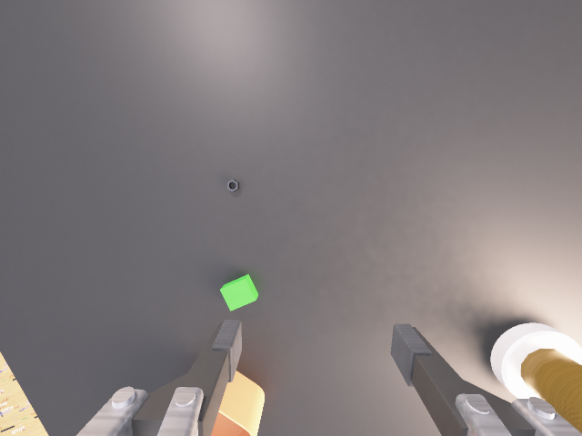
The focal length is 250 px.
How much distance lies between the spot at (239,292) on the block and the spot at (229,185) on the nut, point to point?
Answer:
~5.1 inches.
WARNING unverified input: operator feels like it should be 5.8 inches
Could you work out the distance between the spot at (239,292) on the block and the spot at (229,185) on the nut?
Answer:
~5.1 inches.
